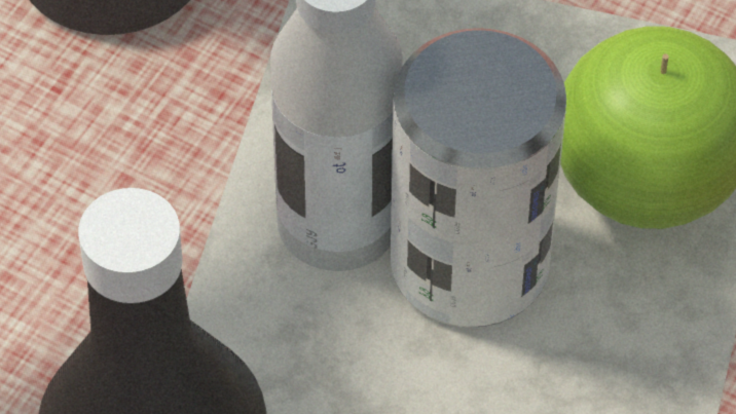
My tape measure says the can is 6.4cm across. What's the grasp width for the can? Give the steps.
Actual size = 6.4 cm, as given
There's nothing to calculate: the width is 6.4 cm.
